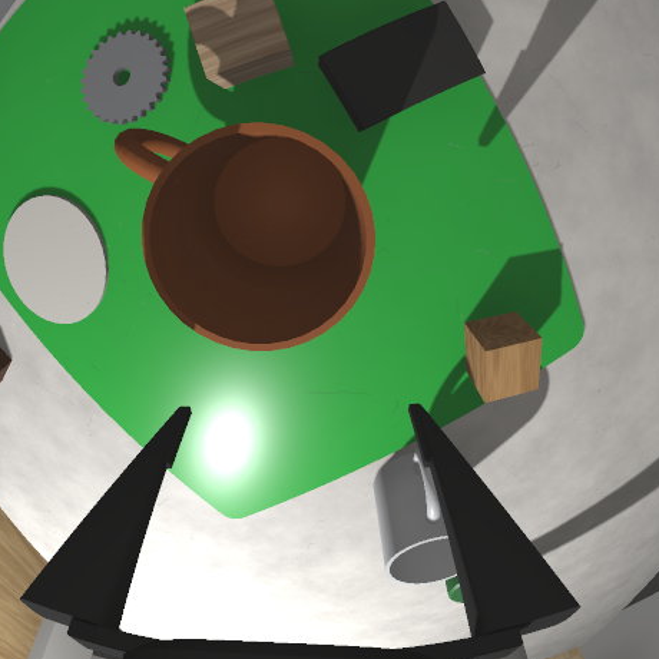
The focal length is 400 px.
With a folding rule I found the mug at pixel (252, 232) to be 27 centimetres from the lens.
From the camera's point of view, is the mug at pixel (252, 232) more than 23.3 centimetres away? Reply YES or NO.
YES
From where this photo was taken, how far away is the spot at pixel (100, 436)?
approximately 36.4 centimetres
